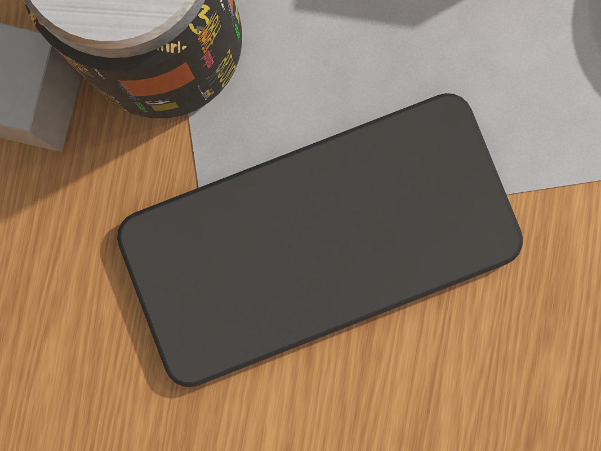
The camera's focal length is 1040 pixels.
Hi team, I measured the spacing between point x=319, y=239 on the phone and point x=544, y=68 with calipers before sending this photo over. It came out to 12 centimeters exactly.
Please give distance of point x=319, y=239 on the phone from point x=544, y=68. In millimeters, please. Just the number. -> 120
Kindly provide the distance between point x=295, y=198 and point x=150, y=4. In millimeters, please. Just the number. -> 123
